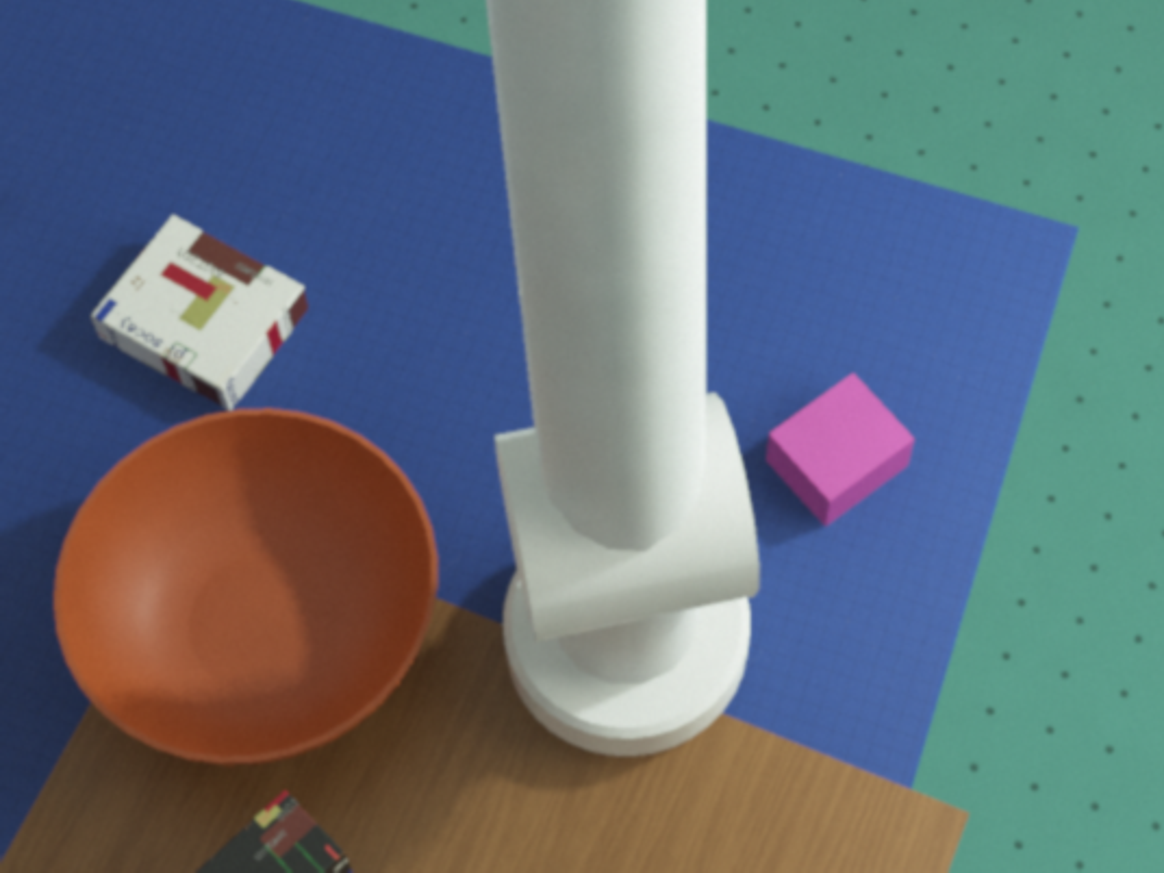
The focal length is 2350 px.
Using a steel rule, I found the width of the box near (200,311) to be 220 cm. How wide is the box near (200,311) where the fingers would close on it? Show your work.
220 cm can't be right, so I'll go by the picture.
Distance: about 124.9 cm
Edge pixels: (129, 271), (275, 353)
Span in pixels = sqrt((275 - 129)^2 + (353 - 271)^2) = 167 px
Real span = distance * span in pixels / focal length = 124.9 * 167 / 2350 = 8.9 cm
